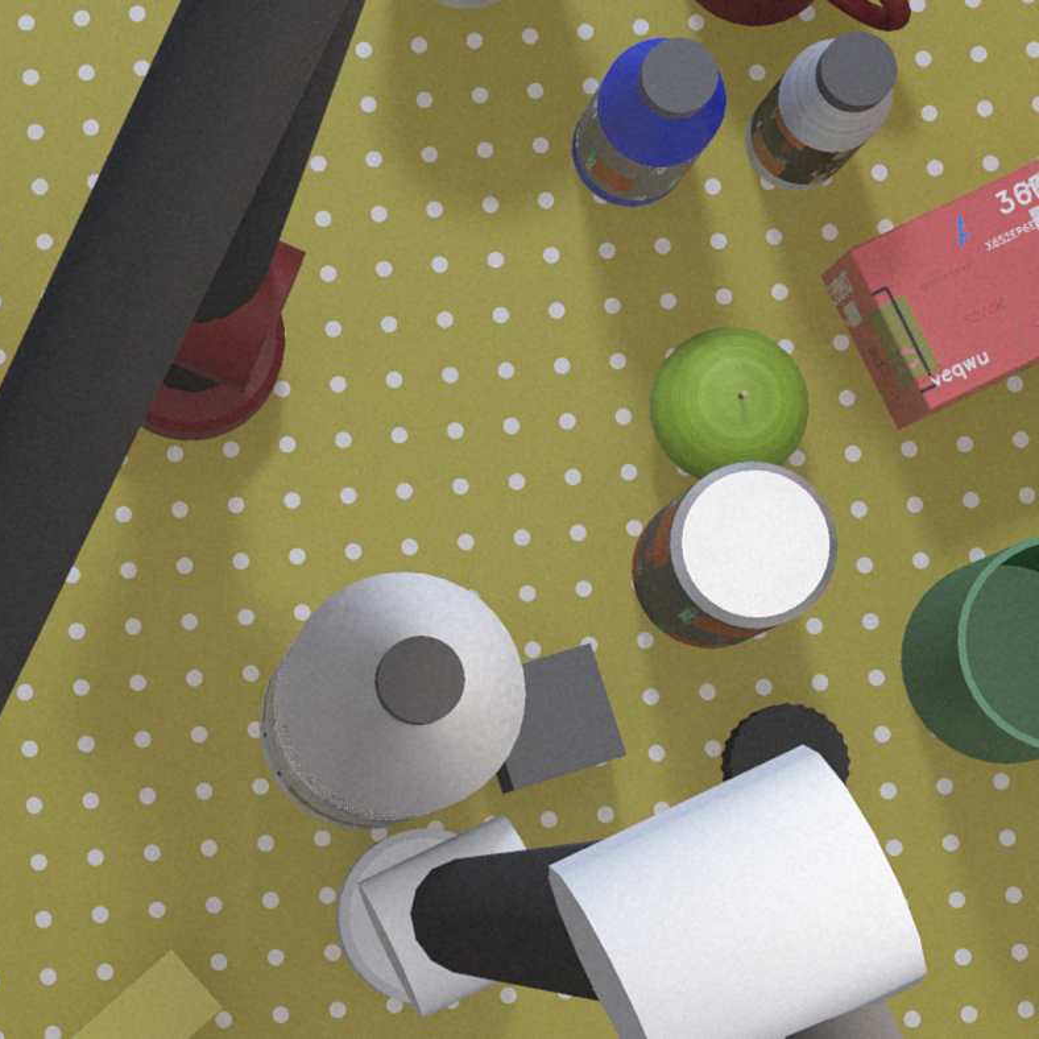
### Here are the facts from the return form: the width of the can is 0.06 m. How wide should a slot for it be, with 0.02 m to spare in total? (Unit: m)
0.08 m.

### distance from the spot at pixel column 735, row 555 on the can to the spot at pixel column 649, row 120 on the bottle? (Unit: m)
Approx. 0.17 m.

